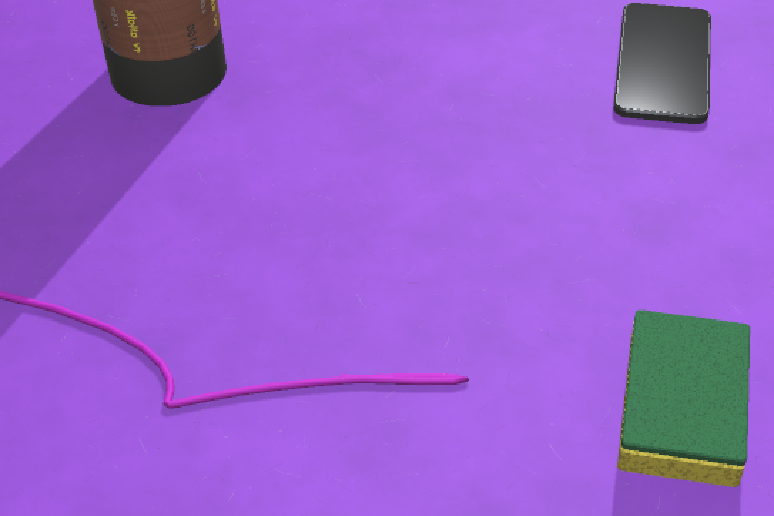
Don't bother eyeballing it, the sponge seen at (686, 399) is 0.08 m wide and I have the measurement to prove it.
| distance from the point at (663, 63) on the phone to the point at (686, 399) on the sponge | 0.42 m |
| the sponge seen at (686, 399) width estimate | 0.08 m |
